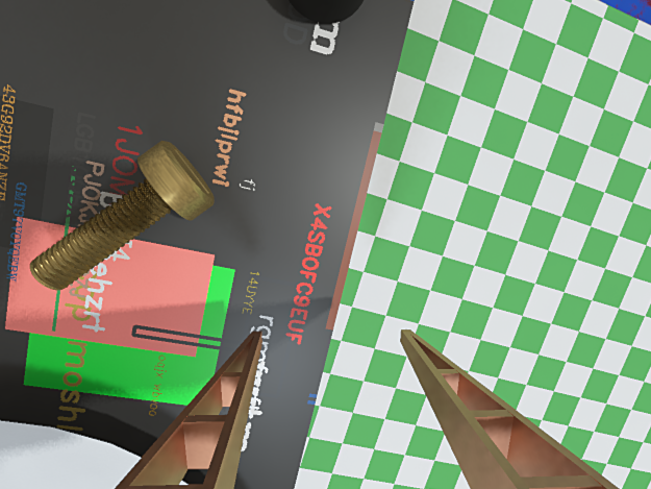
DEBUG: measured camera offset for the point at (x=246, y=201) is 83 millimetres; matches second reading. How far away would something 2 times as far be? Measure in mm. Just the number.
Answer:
166
